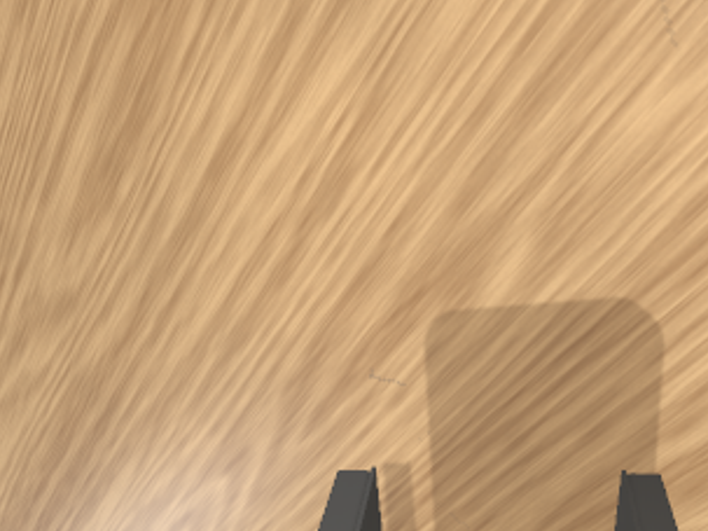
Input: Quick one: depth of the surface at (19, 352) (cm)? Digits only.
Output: 20
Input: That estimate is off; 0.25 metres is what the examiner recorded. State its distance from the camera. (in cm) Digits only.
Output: 25
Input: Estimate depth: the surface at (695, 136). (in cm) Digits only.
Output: 11.9
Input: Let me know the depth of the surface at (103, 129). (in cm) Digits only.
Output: 19.9
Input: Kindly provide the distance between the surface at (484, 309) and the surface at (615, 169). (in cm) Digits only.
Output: 4.1
